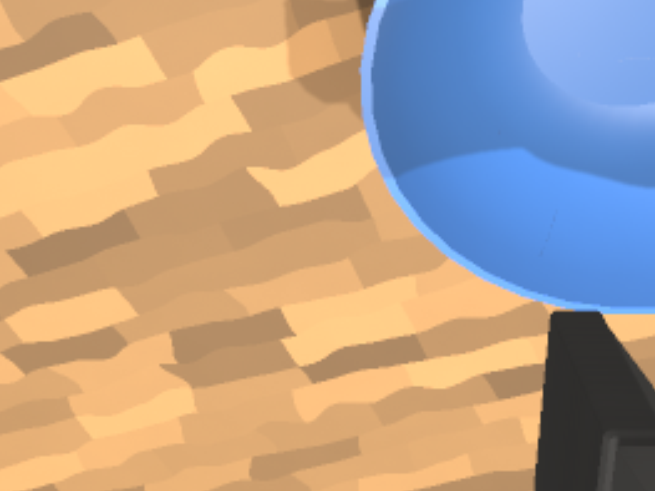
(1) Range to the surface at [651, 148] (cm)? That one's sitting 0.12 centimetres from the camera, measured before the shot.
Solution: I think there's been a mix-up: it looks like 34 centimetres, not 0.12 centimetres.
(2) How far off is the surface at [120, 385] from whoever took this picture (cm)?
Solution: 44.2 centimetres.
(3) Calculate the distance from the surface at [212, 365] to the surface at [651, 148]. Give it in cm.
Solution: 19.6 centimetres.
